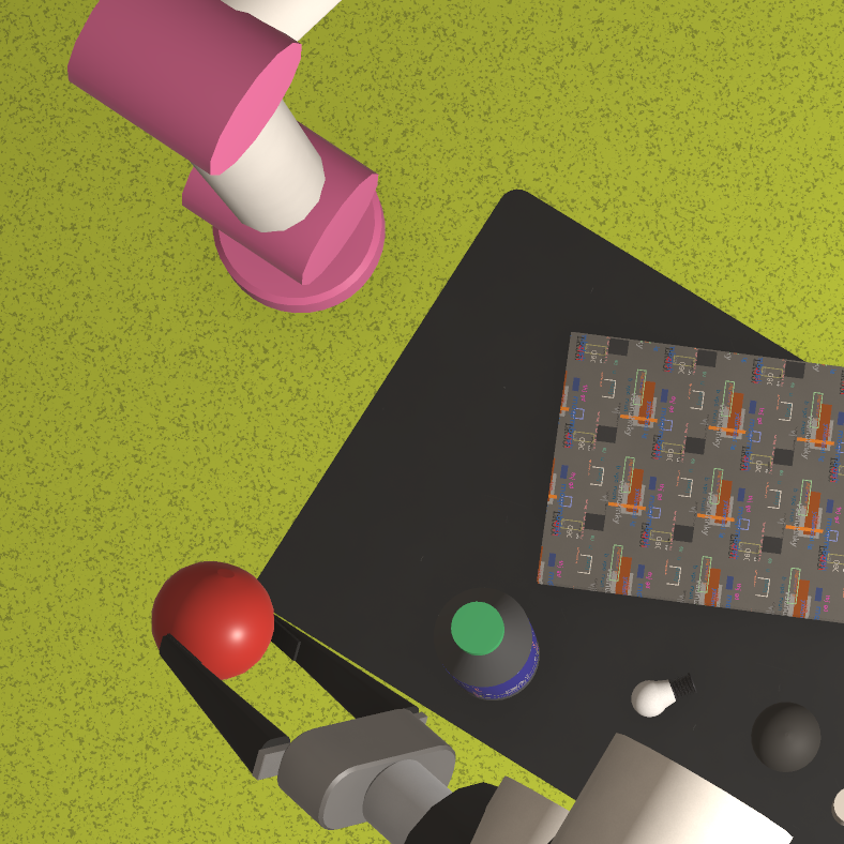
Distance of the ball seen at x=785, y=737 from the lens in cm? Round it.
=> 239 cm
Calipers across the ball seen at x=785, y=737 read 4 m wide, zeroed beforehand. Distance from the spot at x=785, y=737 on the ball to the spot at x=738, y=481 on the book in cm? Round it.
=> 17 cm
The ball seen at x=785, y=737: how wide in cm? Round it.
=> It looks closer to 4 cm, so I'd double-check that 4 m.
